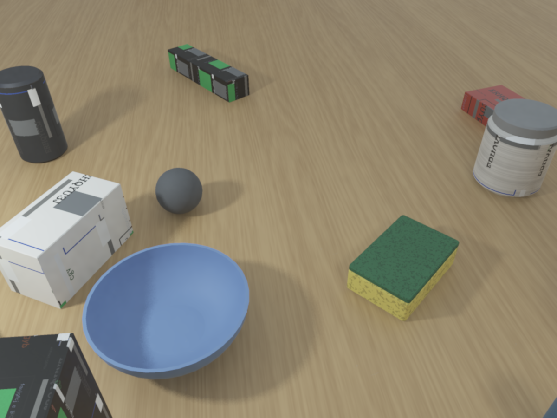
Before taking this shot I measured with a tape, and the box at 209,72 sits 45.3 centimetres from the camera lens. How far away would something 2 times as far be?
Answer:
That comes to 90.6 centimetres.
